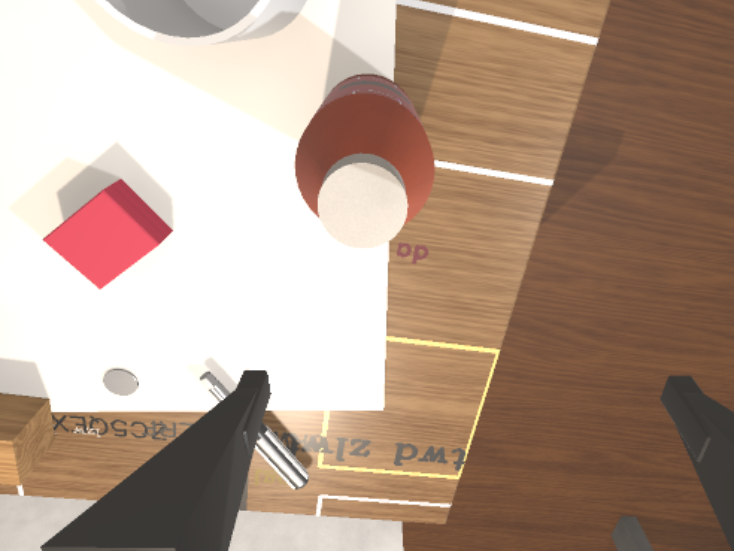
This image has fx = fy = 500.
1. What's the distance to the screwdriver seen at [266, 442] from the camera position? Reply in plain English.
The distance between the lens and the screwdriver seen at [266, 442] is 15.5 inches.
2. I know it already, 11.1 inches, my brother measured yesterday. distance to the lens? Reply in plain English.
The distance from the camera to the screwdriver seen at [266, 442] is 11.1 inches.
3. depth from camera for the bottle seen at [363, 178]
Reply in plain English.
The distance between the lens and the bottle seen at [363, 178] is 4.6 inches.
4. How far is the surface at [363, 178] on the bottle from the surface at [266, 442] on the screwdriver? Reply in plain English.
The 3D distance between the surface at [363, 178] on the bottle and the surface at [266, 442] on the screwdriver comes to 8.3 inches.
